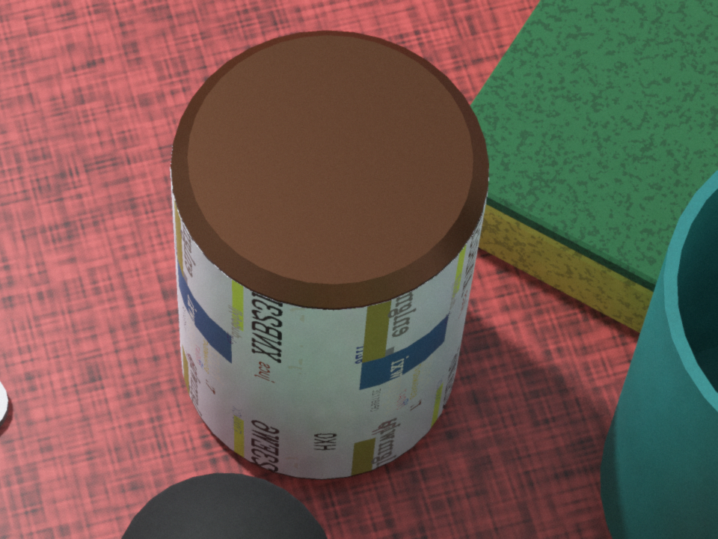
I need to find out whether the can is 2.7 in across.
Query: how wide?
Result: 2.8 in.
